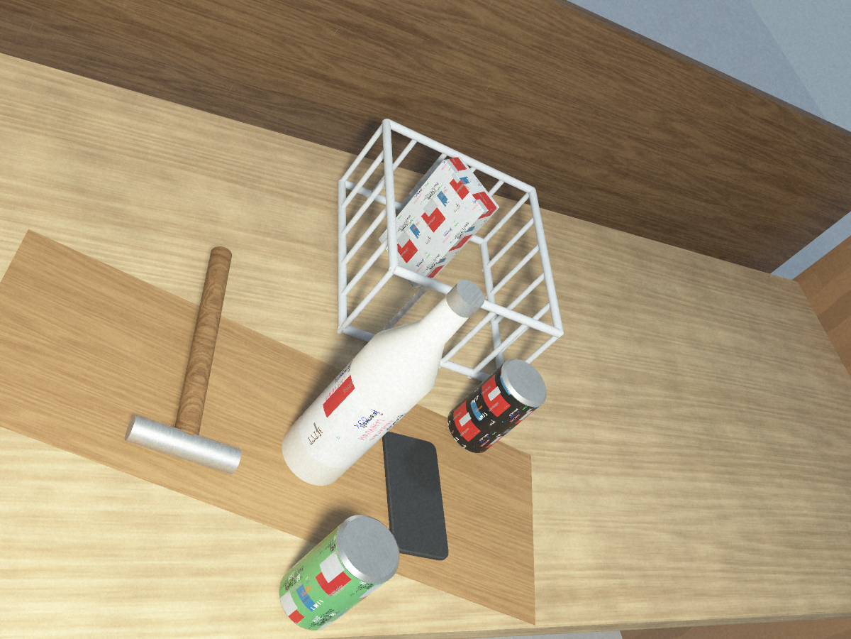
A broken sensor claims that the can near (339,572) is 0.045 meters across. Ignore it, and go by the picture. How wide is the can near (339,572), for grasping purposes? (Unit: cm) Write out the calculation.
Distance from the camera: about 86.7 cm
Opposite edges: (317, 545), (359, 600)
Span in pixels = sqrt((359 - 317)^2 + (600 - 545)^2) = 69 px
Focal length: about 960 px
True span = distance from the camera * span in pixels / focal length = 86.7 * 69 / 960 = 6.2 cm
